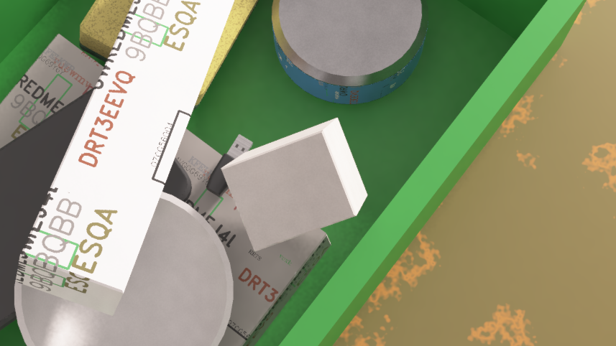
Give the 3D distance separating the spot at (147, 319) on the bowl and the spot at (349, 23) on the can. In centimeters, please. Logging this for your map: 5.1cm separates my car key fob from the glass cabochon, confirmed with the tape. 18.8
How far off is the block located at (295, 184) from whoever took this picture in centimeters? 42.9
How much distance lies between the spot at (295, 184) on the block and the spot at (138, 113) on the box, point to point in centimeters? 7.6
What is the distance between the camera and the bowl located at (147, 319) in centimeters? 47.4
